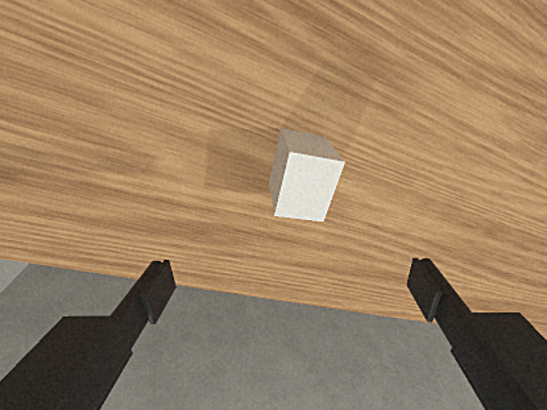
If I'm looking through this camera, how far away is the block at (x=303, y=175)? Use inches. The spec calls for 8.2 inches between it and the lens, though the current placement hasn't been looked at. About 6.6 inches.
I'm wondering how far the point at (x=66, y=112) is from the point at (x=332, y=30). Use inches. About 7.1 inches.
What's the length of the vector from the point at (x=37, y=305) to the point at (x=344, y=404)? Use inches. About 26.5 inches.
